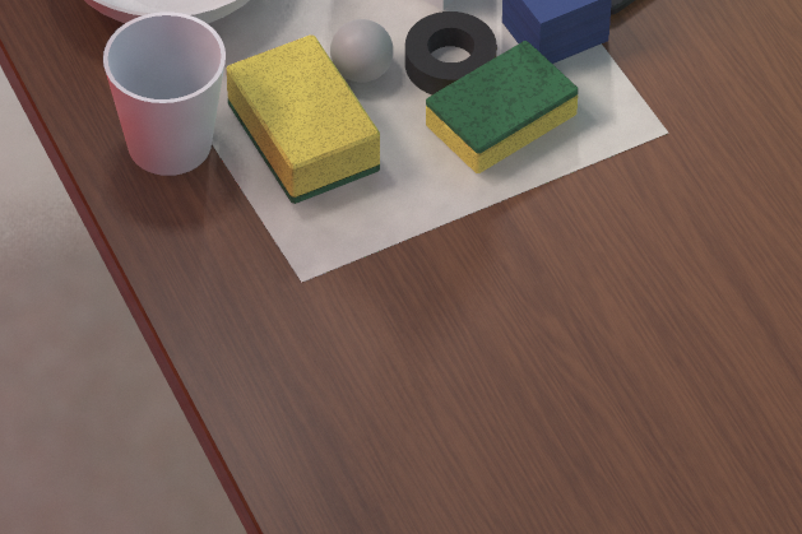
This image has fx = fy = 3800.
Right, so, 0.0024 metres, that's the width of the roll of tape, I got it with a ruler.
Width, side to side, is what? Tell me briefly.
About 0.06 metres, going by the photo. Is 0.0024 metres a typo?
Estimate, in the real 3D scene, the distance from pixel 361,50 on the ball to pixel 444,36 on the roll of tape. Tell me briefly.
Around 0.07 metres, point to point.
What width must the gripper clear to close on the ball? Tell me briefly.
Around 0.04 metres across.
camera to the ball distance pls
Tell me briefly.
It's roughly 2.55 metres from the lens.
